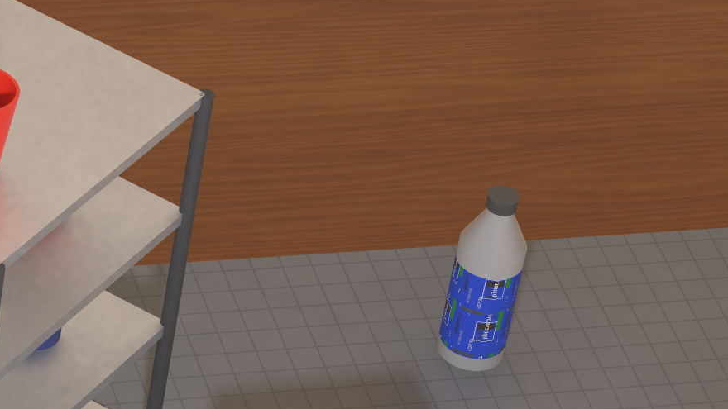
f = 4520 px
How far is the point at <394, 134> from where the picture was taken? 5.98 meters.
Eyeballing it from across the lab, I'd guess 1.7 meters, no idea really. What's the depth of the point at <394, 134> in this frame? 5.98 meters.
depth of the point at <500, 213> 4.23 meters.
